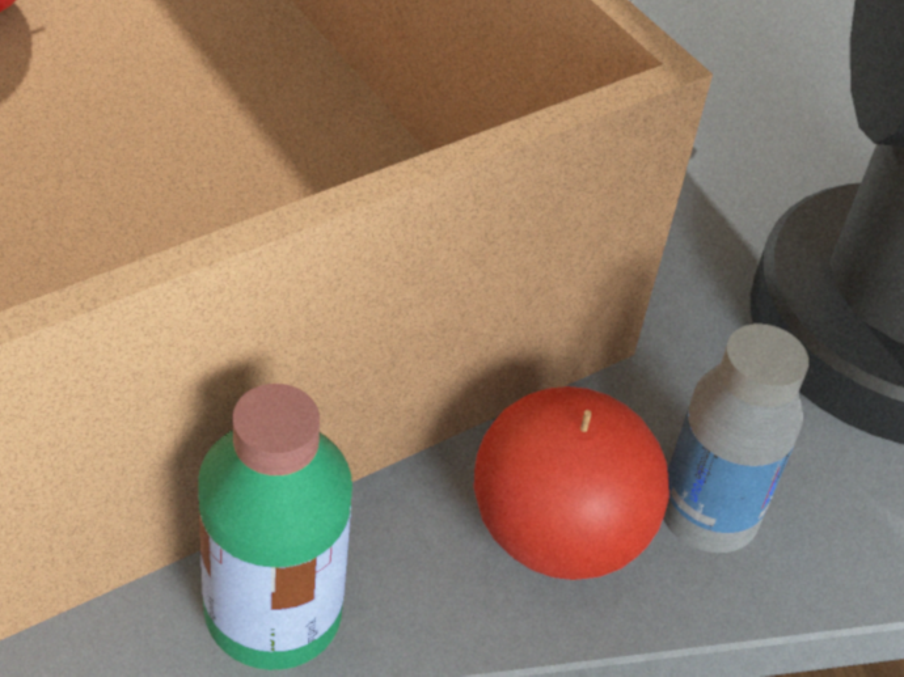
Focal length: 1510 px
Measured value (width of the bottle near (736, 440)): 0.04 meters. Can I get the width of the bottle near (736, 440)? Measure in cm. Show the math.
Actual span: about 4.0 cm (given)
Answer: 4.0 cm
